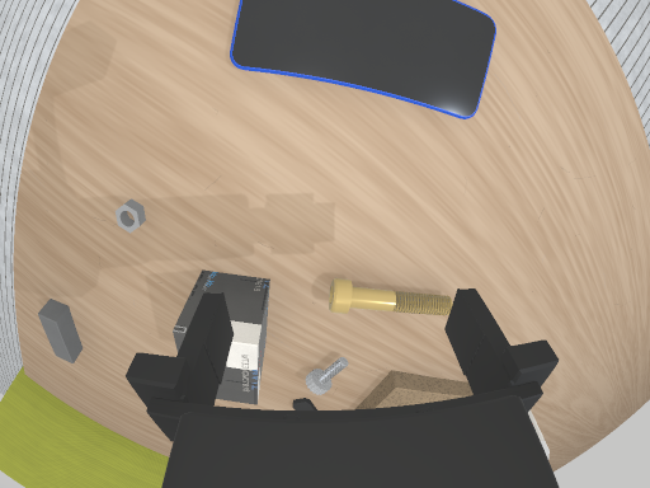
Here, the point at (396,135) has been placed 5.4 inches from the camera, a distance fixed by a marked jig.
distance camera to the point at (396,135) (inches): 5.4
